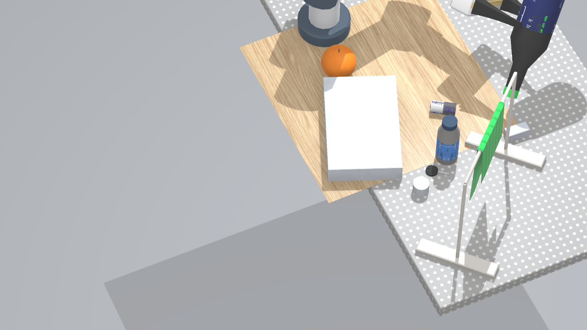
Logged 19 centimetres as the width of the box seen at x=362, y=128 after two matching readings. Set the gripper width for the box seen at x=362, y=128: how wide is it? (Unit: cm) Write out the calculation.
Actual span ≈ 19.0 cm (given)
So the width is 19.0 cm.
